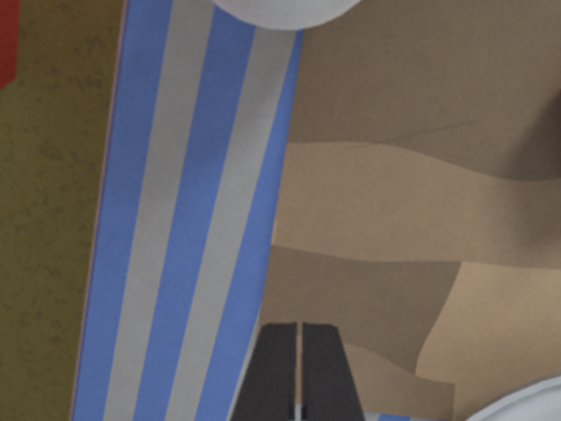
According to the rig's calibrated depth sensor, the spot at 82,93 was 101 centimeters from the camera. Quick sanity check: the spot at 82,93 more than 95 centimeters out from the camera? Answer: yes
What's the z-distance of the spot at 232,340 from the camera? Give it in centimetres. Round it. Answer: roughly 24 centimeters
